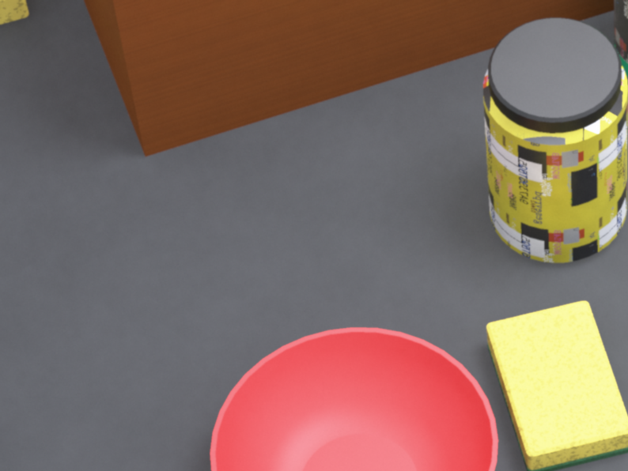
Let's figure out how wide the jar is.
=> approx. 0.3 feet
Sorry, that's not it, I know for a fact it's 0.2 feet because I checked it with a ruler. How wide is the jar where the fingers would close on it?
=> 0.2 feet
